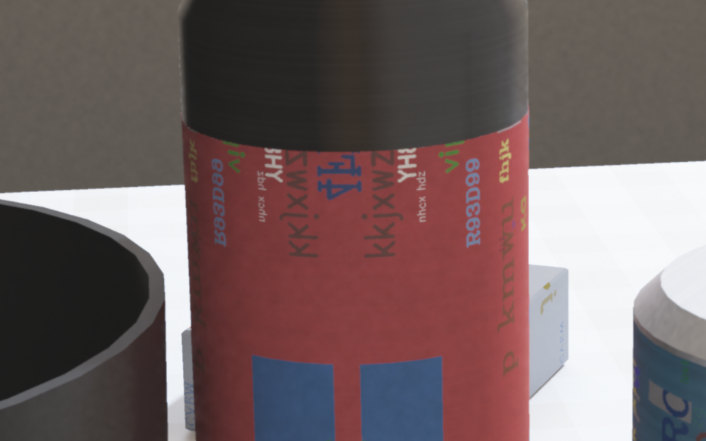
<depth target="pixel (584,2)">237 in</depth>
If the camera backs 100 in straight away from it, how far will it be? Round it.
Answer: 337 in
